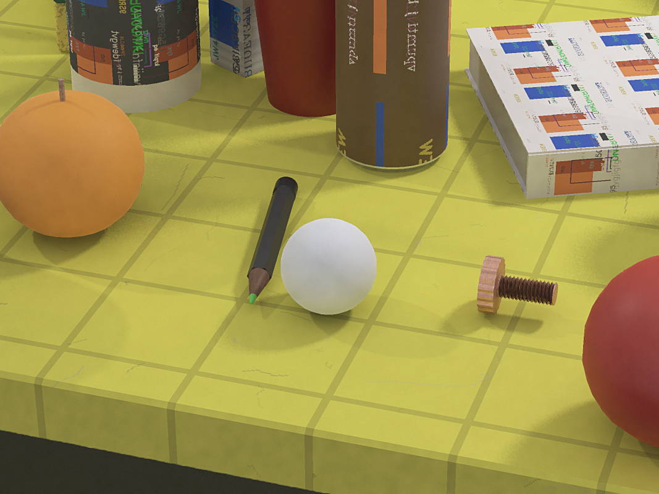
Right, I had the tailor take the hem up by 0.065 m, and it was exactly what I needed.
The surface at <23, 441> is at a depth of 1.823 m.
